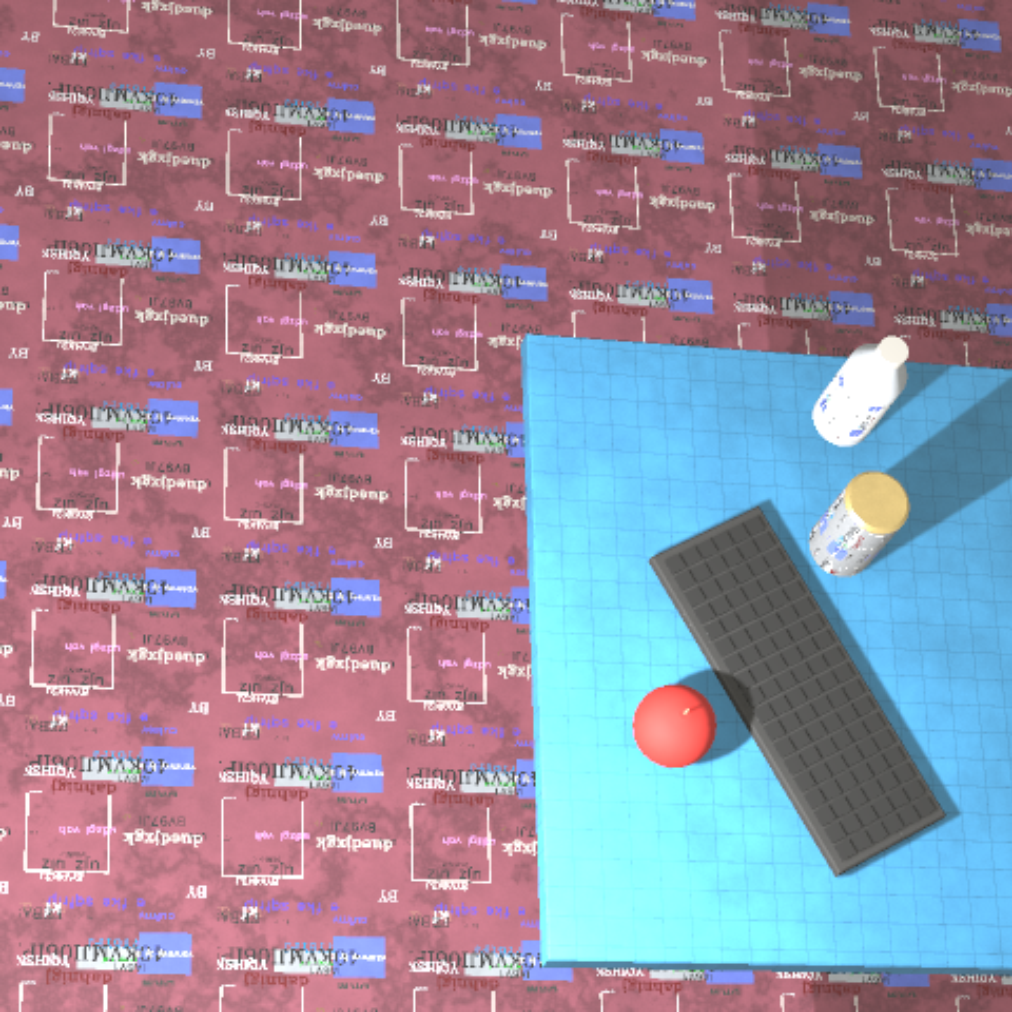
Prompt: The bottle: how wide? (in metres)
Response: 0.06

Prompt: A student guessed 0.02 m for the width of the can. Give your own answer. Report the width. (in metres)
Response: 0.06

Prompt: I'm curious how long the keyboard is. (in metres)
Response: 0.36

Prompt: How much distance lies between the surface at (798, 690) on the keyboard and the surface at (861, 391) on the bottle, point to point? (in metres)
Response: 0.3

